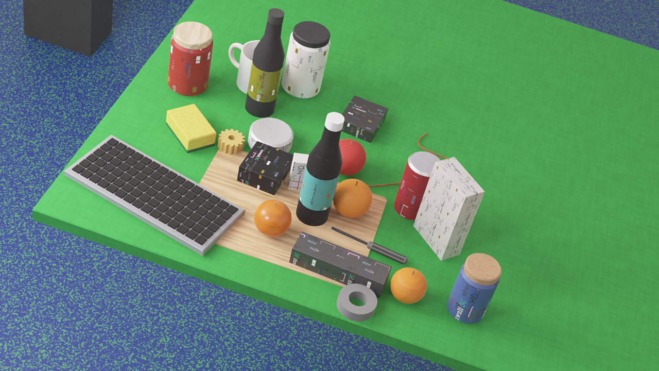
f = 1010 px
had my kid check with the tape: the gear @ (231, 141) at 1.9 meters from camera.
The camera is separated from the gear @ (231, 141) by 1.9 meters.
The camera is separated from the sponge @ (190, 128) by 1.89 meters.
